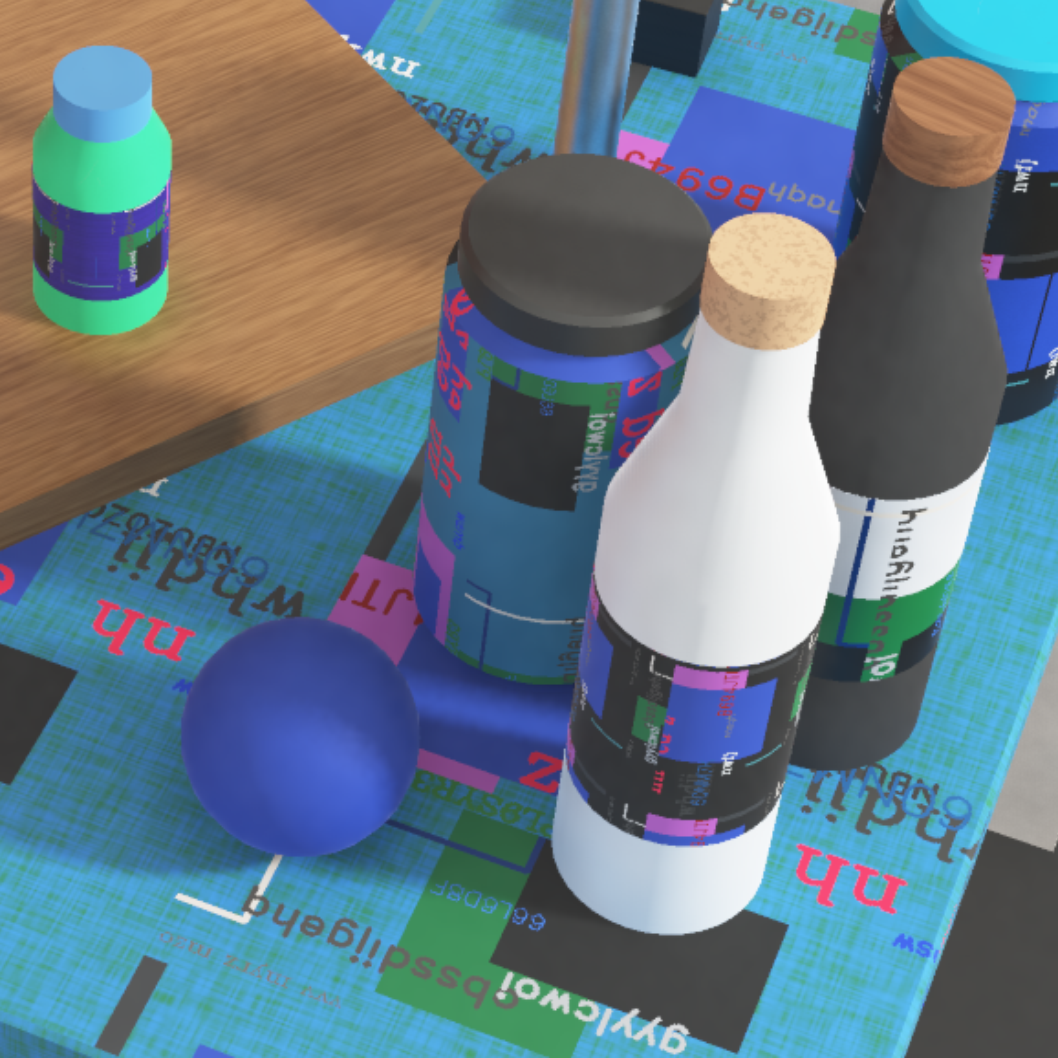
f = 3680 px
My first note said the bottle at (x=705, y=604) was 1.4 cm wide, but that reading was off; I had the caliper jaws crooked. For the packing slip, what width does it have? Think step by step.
Depth: about 93.7 cm
Endpoints: (597, 547), (824, 598)
Span in pixels = sqrt((824 - 597)^2 + (598 - 547)^2) = 233 px
True span = depth * span in pixels / focal length = 93.7 * 233 / 3680 = 5.9 cm
